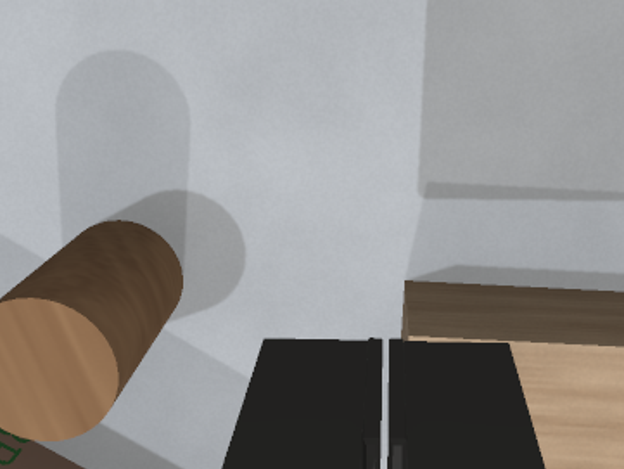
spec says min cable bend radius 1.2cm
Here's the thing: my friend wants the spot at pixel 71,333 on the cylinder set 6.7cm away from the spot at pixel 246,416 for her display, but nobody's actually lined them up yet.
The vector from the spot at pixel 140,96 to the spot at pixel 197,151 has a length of 1.6cm.
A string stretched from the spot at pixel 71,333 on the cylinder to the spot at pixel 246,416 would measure 6.8cm.
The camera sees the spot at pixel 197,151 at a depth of 16.3cm.
